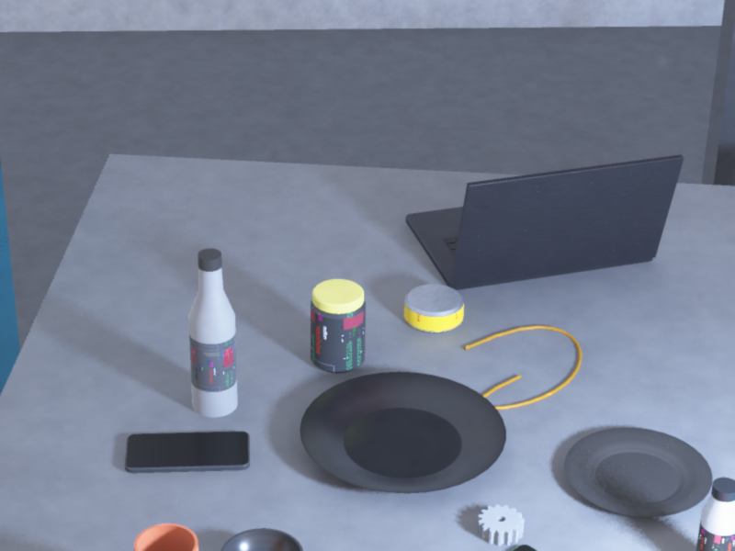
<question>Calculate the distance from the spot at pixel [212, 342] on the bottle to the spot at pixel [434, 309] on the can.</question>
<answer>1.2 feet</answer>
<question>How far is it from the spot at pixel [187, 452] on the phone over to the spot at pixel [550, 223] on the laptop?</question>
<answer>2.2 feet</answer>
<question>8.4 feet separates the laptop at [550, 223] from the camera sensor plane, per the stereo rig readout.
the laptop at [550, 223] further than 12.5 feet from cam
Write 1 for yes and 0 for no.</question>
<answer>0</answer>
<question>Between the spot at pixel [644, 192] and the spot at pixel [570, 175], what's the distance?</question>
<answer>0.4 feet</answer>
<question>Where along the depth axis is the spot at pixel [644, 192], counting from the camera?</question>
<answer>8.4 feet</answer>
